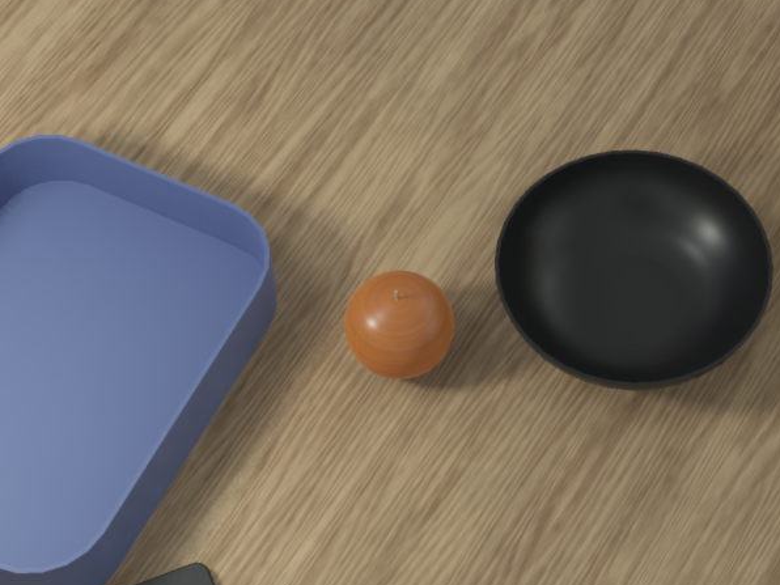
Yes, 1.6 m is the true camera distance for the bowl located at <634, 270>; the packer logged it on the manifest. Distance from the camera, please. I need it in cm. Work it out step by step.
Distance from the camera = 160.0 cm, as given
Answer: 160.0 cm
